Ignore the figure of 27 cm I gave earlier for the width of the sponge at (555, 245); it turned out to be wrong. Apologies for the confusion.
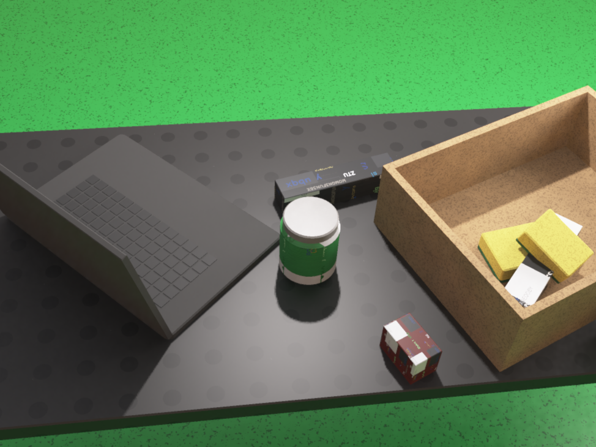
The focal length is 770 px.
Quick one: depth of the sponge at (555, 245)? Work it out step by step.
True span ≈ 8.6 cm
Opposite edges: (532, 223), (576, 269)
Span in the image = √((576 - 532)² + (269 - 223)²) = 64 px
Depth = focal length · true span / span in the image = 770 · 8.6 / 64 = 103.5 cm
